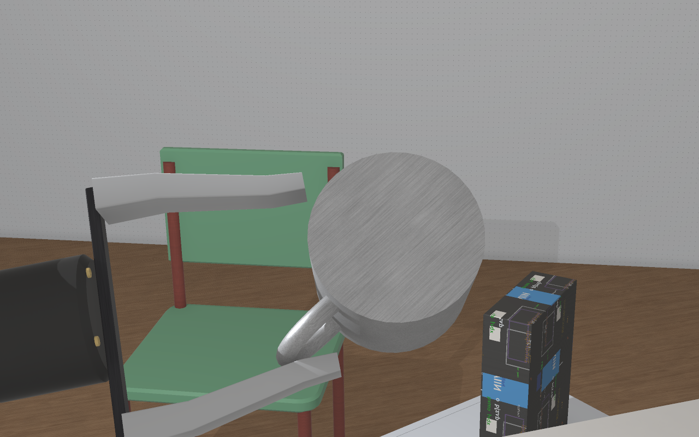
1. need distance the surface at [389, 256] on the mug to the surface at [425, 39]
It comes to 322 centimetres.
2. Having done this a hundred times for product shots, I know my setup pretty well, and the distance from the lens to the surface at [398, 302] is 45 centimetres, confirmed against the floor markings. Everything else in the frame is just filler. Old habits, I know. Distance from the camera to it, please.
The camera is 45 centimetres from the surface at [398, 302].
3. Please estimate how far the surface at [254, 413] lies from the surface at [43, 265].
I get 235 centimetres.
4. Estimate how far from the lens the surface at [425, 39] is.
357 centimetres.
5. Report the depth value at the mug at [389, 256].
It's 46 centimetres away.
